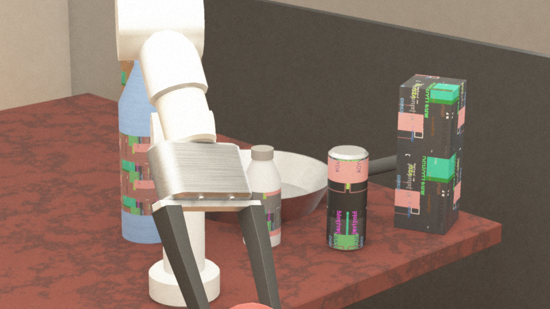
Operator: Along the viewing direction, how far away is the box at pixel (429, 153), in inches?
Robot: 65 in.
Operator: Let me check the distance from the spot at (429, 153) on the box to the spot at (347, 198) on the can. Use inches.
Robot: 6 in.
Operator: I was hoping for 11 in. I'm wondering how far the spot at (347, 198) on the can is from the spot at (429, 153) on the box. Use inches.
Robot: 6 in.
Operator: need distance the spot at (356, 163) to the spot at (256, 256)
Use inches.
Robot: 23 in.
